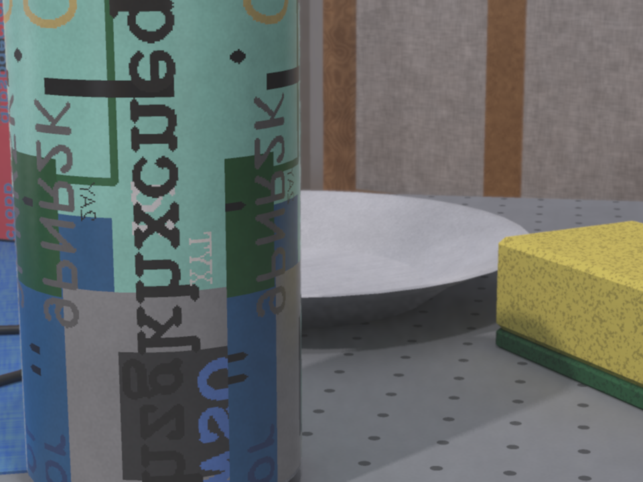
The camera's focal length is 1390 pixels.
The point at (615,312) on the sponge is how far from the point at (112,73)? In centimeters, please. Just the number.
17.3

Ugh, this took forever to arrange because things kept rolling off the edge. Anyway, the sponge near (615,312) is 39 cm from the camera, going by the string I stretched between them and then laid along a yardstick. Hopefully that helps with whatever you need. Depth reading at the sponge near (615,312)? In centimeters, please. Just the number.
39

